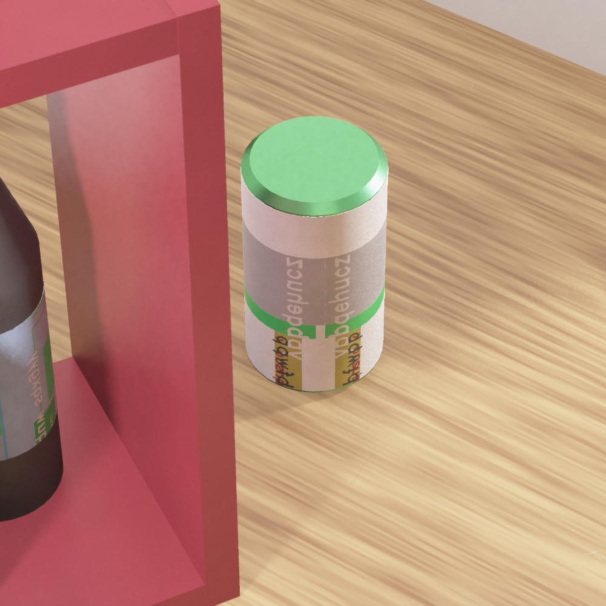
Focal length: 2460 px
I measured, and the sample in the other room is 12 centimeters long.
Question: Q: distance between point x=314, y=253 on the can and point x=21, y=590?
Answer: 19.6 centimeters.

